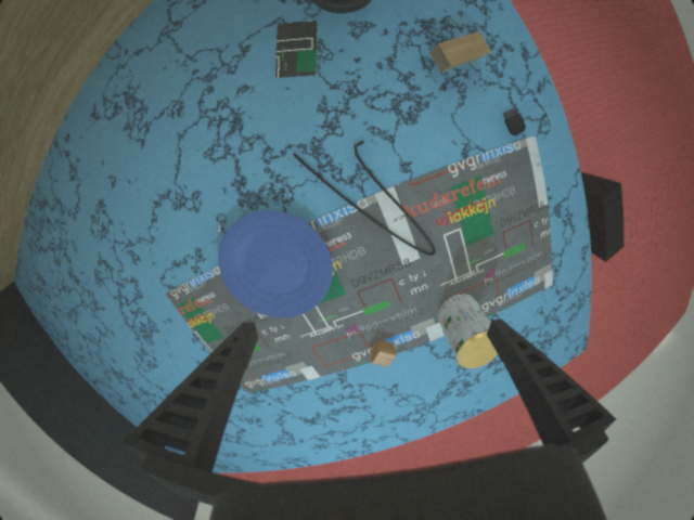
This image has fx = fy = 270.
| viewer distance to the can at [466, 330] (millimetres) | 343 |
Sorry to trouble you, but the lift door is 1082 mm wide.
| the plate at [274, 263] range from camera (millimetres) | 393 |
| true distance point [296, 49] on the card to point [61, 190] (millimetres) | 565 |
